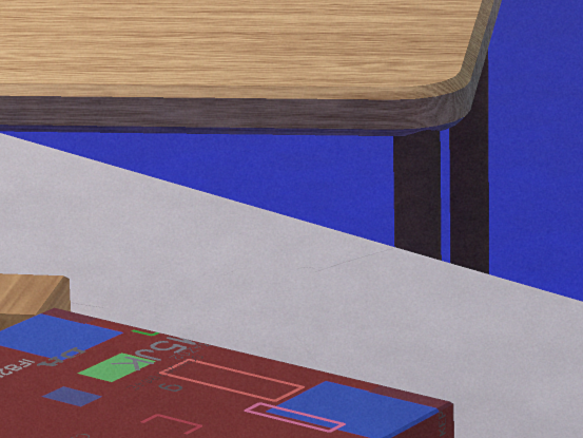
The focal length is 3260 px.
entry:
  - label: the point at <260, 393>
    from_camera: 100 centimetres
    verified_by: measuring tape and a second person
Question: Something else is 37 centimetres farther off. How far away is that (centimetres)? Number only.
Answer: 137

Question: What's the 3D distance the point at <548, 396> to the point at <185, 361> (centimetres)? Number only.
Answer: 13

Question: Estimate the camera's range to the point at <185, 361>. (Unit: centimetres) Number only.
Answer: 102.8

